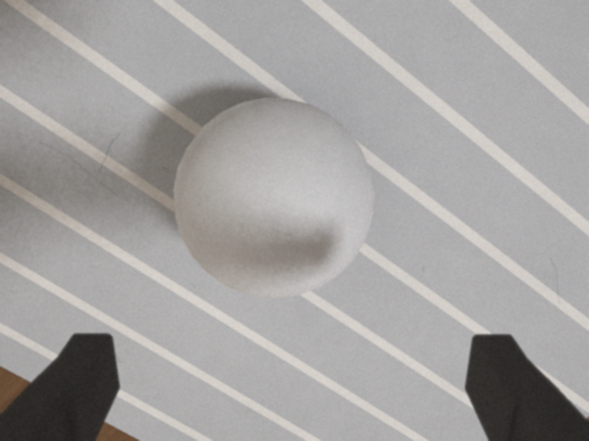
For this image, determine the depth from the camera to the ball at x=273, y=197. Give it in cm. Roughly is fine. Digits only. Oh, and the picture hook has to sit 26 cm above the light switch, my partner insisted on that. 14
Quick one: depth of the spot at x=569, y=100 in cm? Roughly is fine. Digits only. 20
